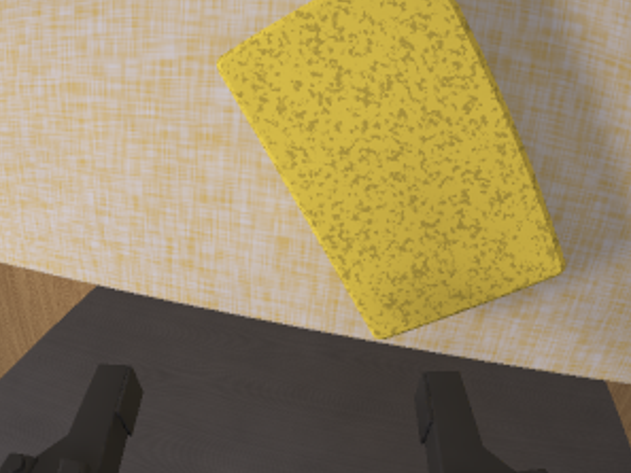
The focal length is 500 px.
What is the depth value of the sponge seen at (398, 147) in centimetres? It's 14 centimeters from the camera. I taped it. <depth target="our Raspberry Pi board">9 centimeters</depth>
14 cm

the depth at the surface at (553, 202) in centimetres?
approximately 16.5 cm

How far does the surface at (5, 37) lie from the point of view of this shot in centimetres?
approximately 17.8 cm

